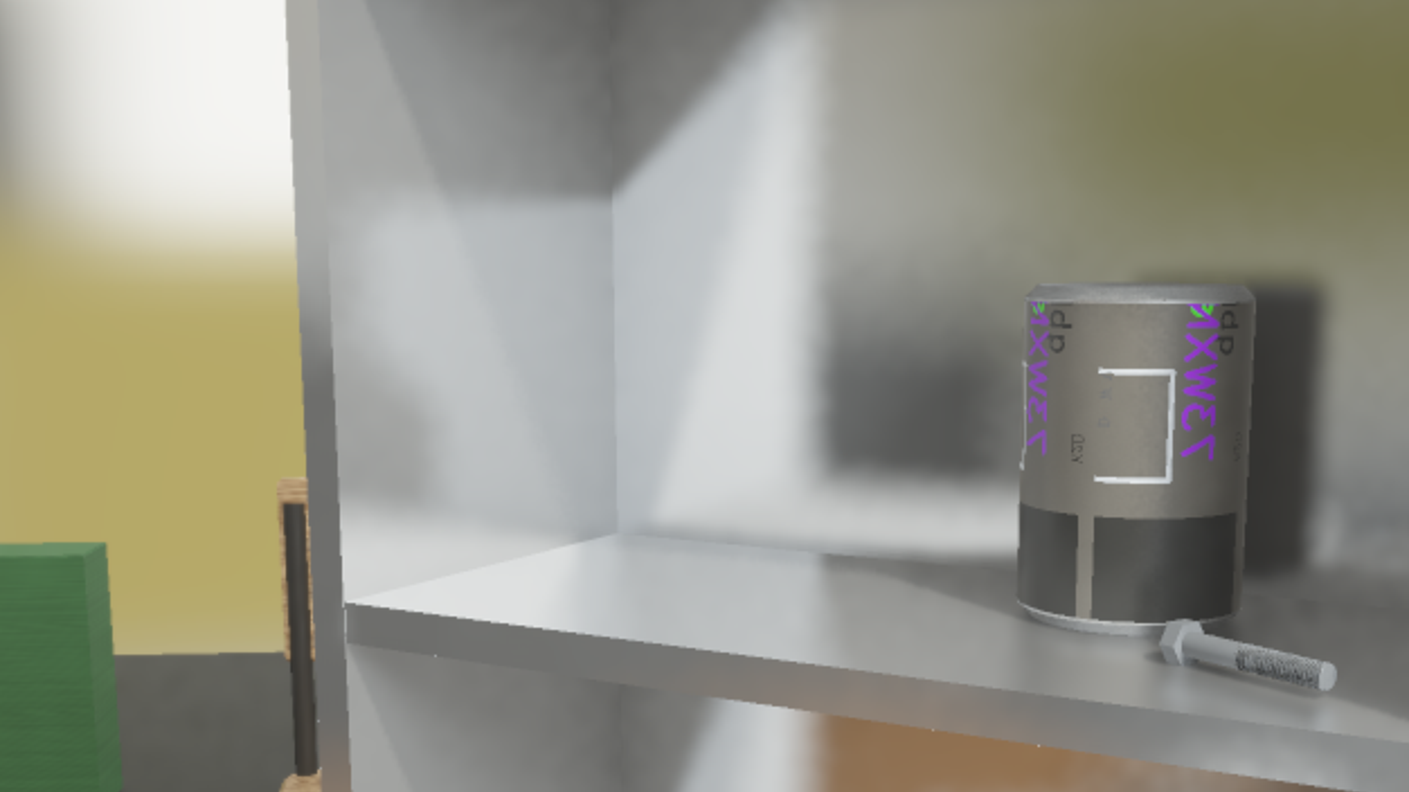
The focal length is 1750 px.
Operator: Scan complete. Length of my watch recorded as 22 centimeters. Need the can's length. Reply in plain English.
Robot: close to 10.9 centimeters
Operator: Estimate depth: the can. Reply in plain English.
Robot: Close to 54.6 centimeters.
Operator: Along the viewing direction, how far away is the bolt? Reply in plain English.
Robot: Depth: 50 centimeters.
